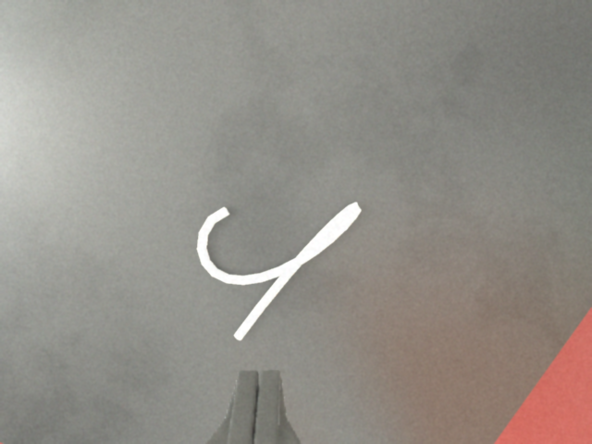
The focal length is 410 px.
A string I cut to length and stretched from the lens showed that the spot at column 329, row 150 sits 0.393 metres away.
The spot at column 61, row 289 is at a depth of 0.392 metres.
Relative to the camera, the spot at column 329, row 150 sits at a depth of 0.393 metres.
